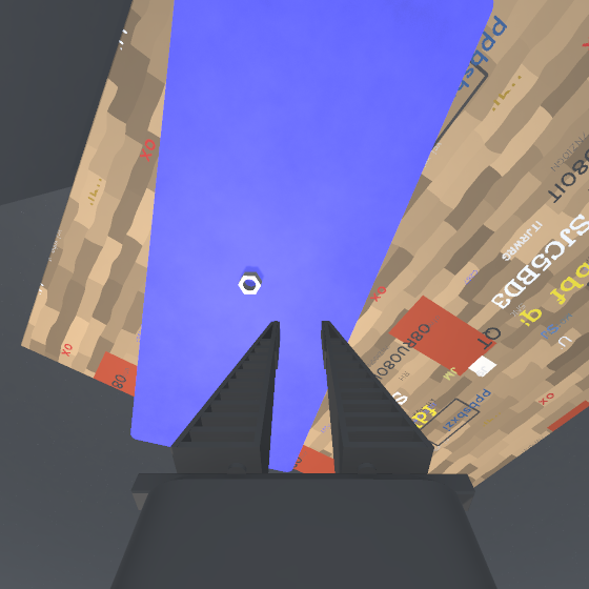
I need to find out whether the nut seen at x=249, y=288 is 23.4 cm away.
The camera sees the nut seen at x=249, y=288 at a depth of 44.6 cm.
